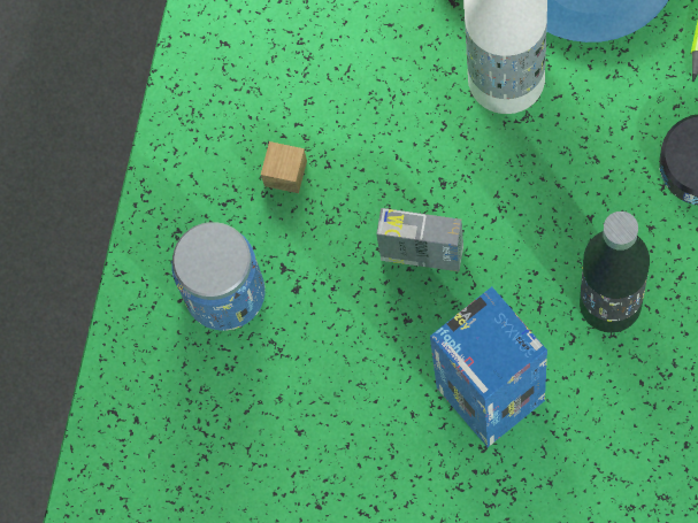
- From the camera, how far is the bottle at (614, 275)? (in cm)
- The z-distance from the camera to the bottle at (614, 275) is 211 centimetres.
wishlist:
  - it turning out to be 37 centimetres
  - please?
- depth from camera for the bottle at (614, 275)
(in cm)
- In camera coordinates, the bottle at (614, 275) has a depth of 211 centimetres.
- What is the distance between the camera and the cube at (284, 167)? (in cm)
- The cube at (284, 167) sits 230 centimetres from the camera.
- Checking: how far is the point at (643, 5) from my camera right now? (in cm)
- The camera is separated from the point at (643, 5) by 235 centimetres.
